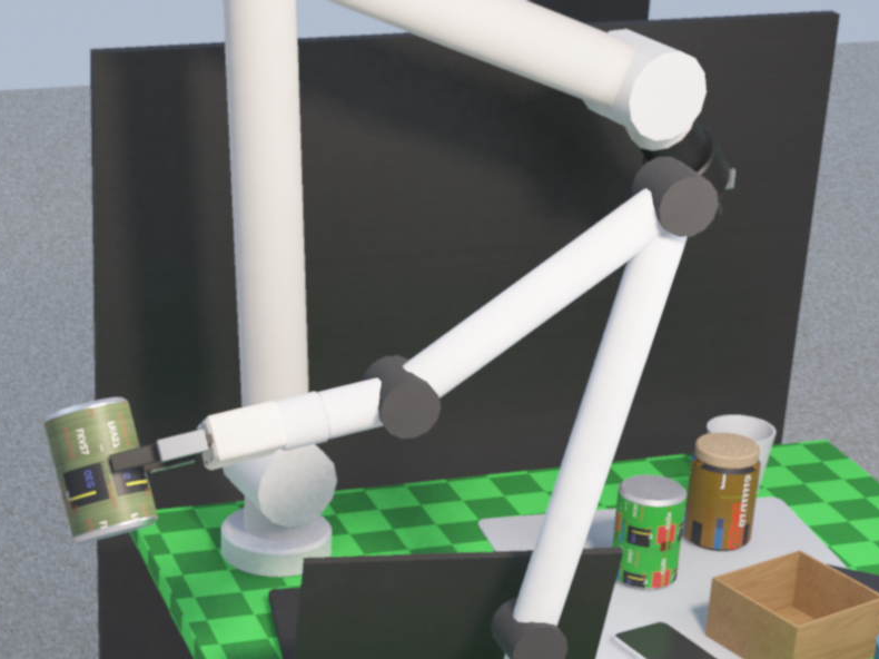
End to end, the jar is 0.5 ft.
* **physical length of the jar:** 0.5 ft
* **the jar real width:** 0.3 ft
